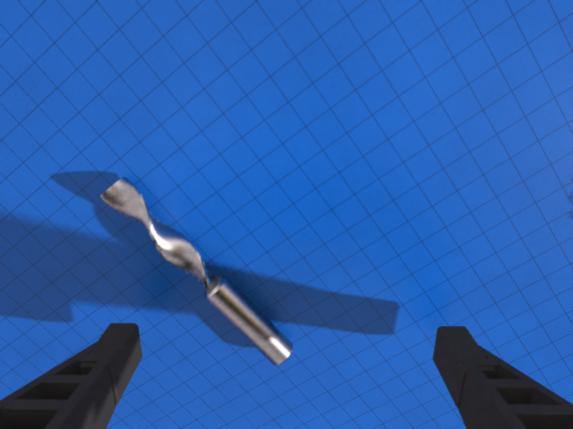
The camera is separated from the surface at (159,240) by 122 millimetres.
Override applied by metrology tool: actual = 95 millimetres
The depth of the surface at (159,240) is 95 millimetres.
